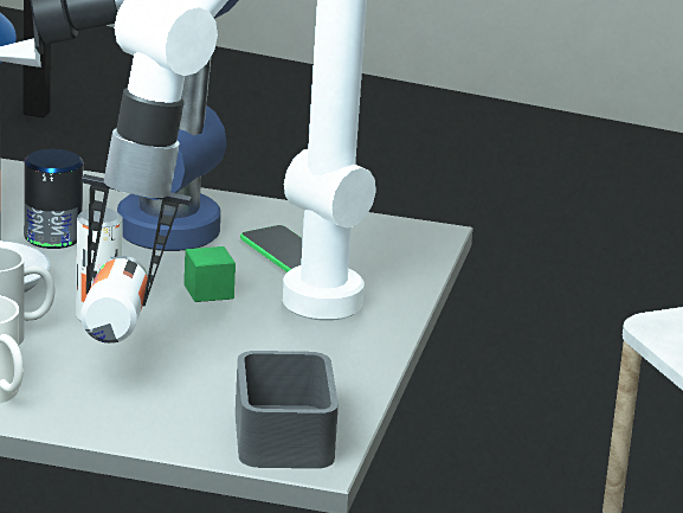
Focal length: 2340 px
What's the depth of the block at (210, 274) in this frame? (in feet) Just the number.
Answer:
9.3
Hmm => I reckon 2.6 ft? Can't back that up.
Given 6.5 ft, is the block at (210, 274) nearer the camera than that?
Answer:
no
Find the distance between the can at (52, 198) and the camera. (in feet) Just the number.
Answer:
9.6
